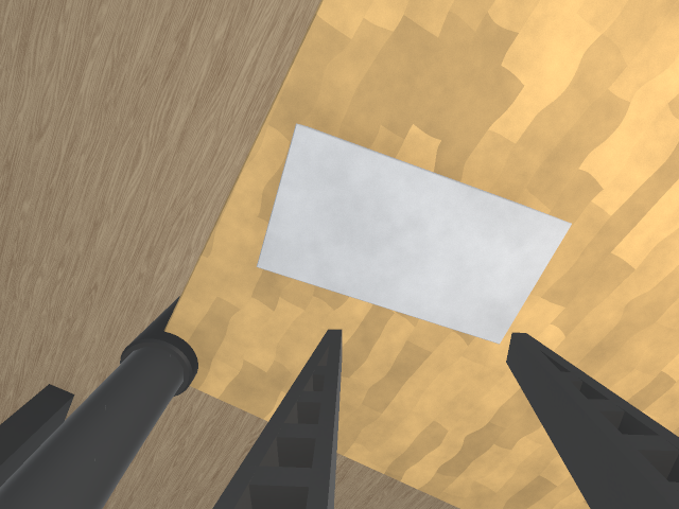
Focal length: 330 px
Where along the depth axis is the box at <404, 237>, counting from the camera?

281 millimeters.

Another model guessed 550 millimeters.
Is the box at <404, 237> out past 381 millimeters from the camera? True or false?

False.

